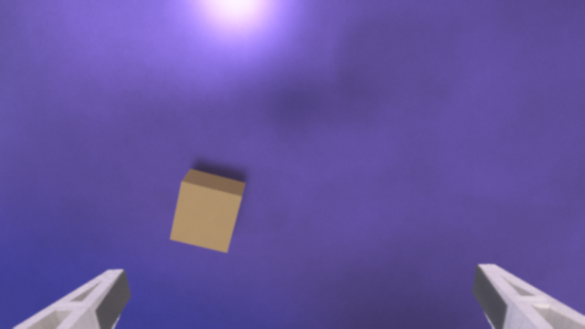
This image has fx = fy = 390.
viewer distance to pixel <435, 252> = 0.236 metres
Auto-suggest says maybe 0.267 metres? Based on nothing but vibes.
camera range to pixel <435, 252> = 0.236 metres
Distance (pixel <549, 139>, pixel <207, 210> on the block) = 0.191 metres
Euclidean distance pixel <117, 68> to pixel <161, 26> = 0.032 metres
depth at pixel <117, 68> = 0.196 metres
